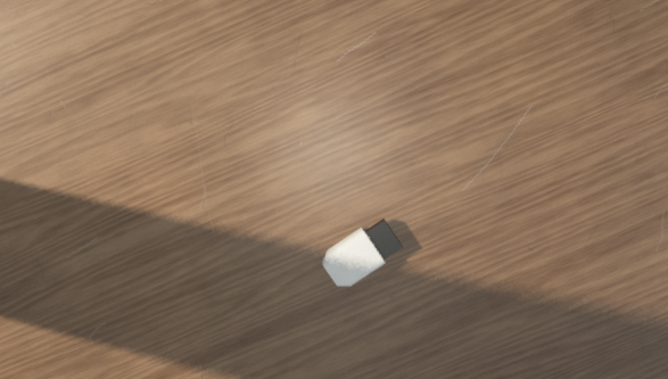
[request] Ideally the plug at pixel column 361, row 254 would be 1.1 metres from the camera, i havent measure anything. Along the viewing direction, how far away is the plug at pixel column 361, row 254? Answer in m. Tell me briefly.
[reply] Somewhere near 0.37 metres.
